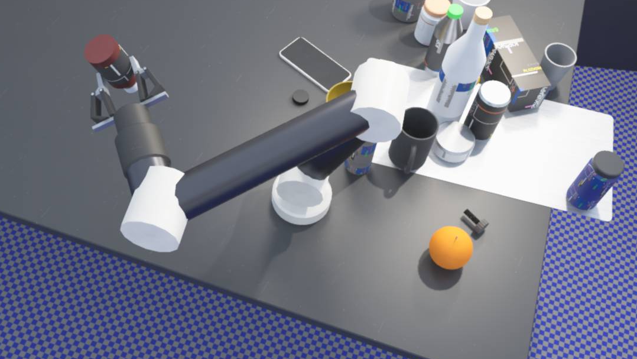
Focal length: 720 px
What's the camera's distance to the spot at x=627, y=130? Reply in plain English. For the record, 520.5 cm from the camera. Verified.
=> The camera is 520.5 cm from the spot at x=627, y=130.
